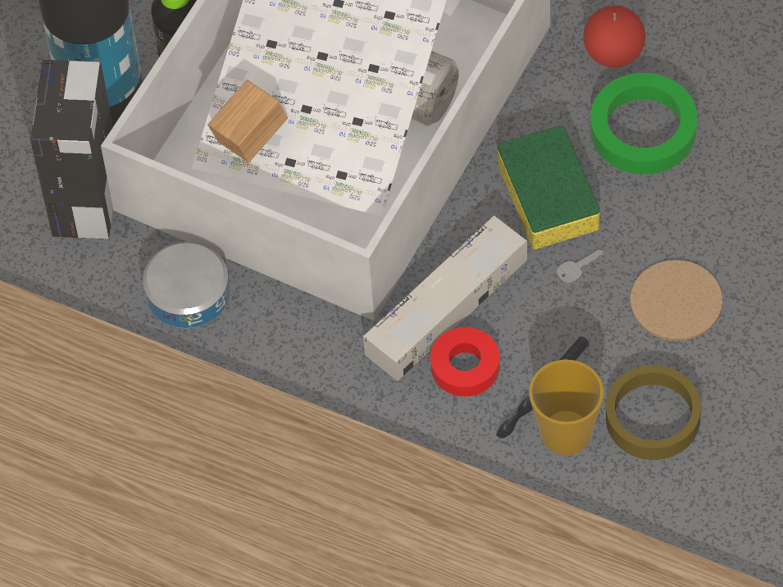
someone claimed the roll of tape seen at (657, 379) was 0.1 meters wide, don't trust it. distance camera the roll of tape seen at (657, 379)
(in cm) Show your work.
Physical size ≈ 9.2 cm
Endpoints: (606, 412), (700, 412)
Size in the image = 700 - 606 = 94 px
Focal length ≈ 3670 px
Distance from the camera = focal length · physical size / size in the image = 3670 · 9.2 / 94 = 359.2 cm
